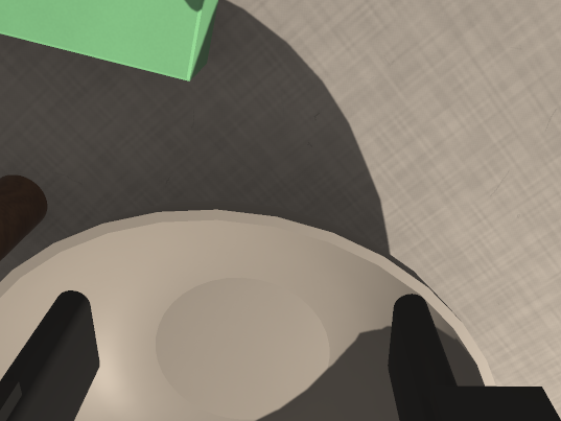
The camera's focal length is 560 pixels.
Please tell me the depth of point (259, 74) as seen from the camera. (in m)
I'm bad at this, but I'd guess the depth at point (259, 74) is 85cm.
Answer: 0.19
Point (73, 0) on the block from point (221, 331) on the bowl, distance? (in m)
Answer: 0.134
